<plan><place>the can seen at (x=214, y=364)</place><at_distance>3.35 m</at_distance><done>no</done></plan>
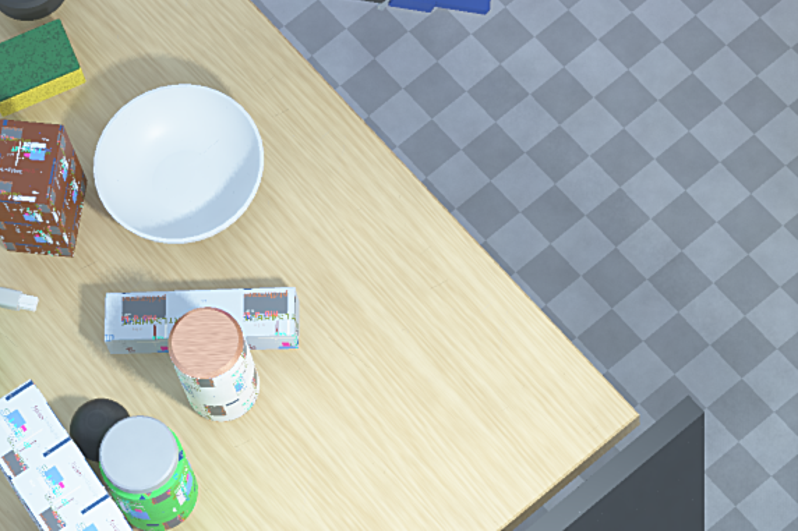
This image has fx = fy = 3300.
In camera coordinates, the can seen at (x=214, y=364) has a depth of 2.83 m.
